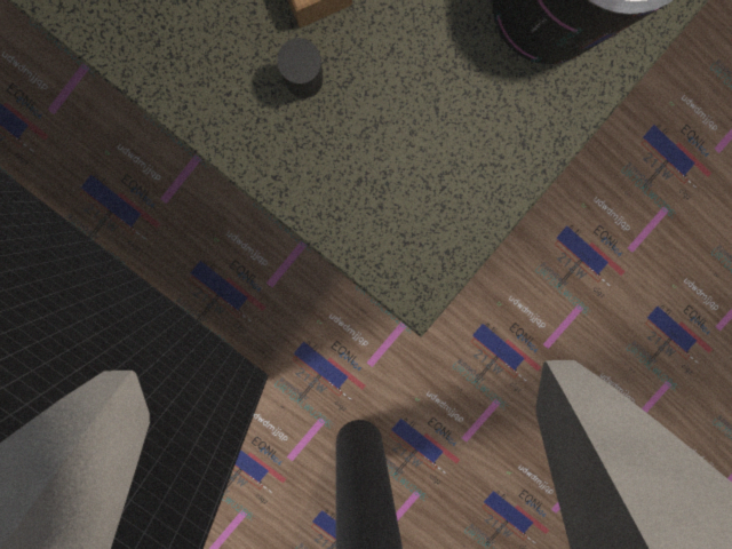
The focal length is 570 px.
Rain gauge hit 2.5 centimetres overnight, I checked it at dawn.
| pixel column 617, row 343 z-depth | 110.7 centimetres |
